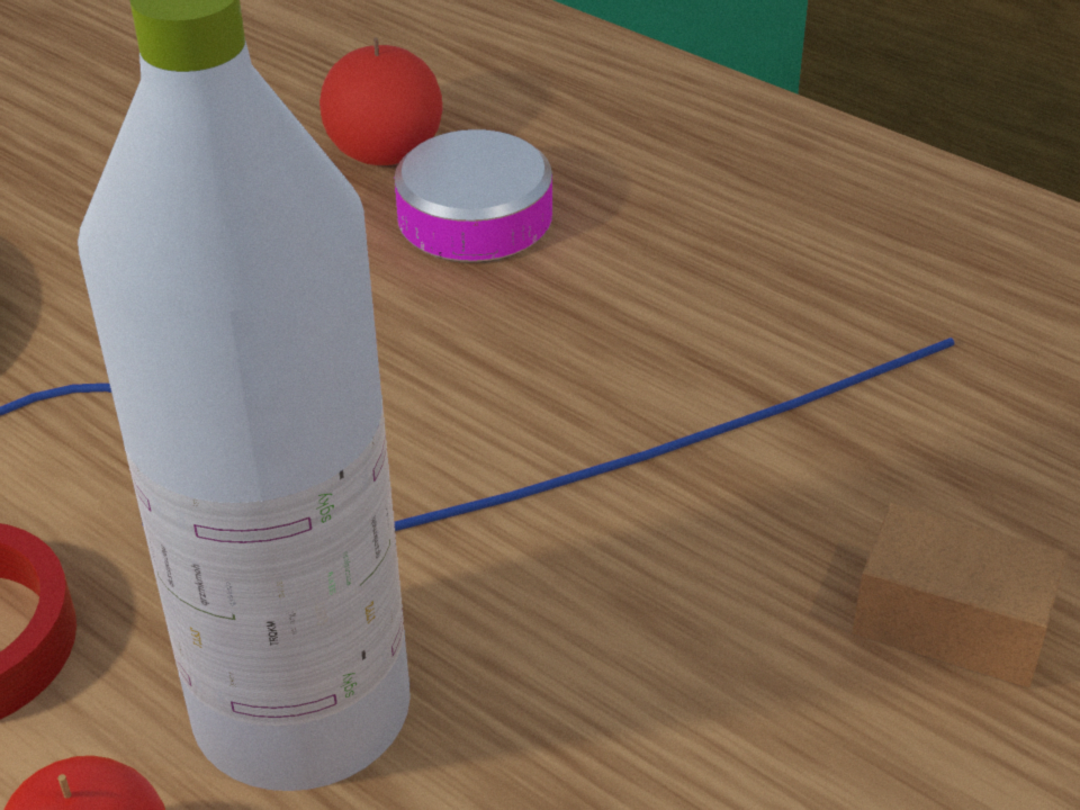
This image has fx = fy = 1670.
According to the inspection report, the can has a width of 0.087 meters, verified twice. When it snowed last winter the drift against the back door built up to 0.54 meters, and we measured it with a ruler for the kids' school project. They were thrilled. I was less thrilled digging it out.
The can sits 0.926 meters from the camera.
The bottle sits 0.539 meters from the camera.
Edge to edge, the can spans 0.087 meters.
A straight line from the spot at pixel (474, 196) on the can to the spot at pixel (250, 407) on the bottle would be 0.408 meters long.
